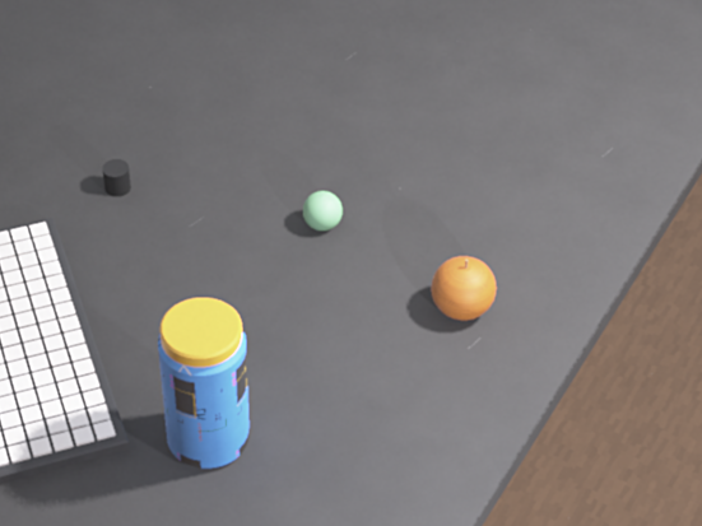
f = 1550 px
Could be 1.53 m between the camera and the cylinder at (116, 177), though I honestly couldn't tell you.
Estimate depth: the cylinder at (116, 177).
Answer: 1.58 m
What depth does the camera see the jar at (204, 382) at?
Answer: 1.27 m
